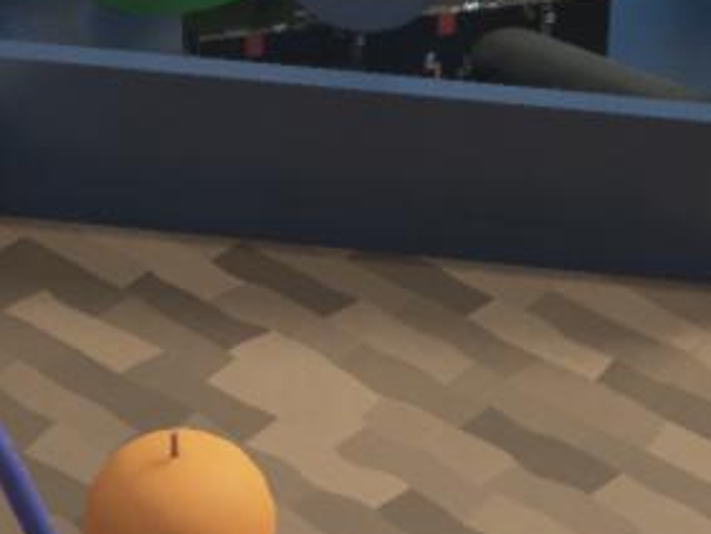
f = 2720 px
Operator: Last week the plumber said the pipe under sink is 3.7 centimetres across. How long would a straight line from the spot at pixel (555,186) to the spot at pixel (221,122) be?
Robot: 13.1 centimetres
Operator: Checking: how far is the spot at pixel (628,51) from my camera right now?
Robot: 118.9 centimetres
